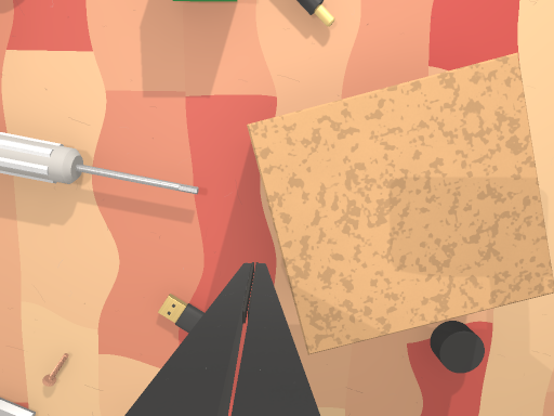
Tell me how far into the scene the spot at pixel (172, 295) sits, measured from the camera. Approx. 22.6 centimetres.
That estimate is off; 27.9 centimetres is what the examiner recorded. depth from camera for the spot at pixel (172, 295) 27.9 centimetres.
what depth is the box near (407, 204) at Approx. 19.6 centimetres.
